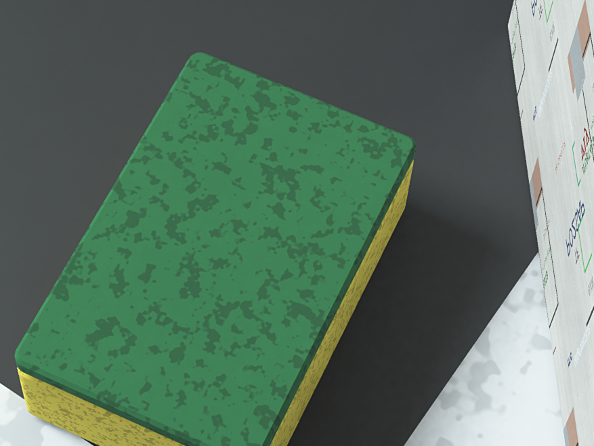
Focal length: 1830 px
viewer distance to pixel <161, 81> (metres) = 0.53
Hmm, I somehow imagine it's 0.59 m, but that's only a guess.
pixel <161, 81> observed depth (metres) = 0.53
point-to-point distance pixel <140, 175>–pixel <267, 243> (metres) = 0.04
